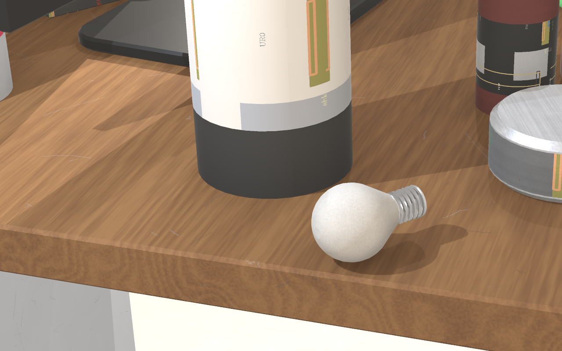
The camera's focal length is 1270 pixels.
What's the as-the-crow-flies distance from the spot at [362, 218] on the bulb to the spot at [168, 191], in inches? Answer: 6 inches
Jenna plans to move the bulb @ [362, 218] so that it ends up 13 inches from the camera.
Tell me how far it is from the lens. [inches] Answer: 23 inches
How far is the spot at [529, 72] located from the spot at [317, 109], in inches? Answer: 6 inches
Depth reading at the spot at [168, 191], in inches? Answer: 27 inches
